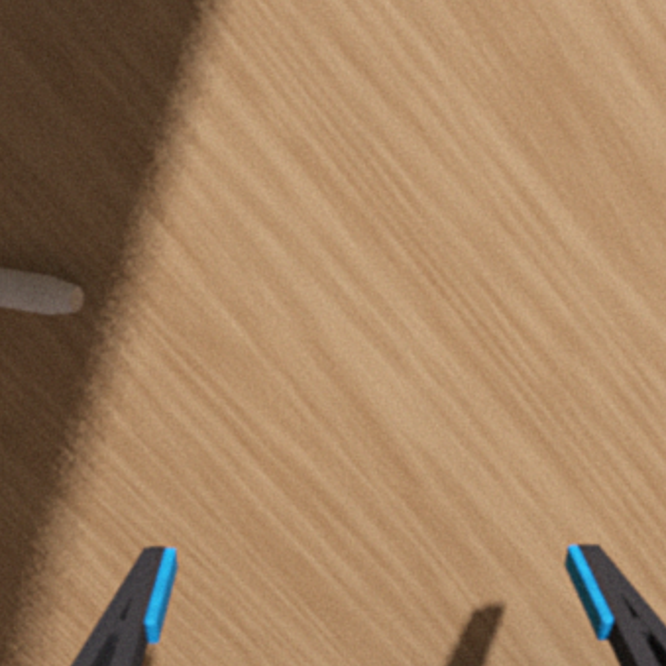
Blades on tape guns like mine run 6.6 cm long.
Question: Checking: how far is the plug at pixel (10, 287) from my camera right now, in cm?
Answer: around 17.4 cm

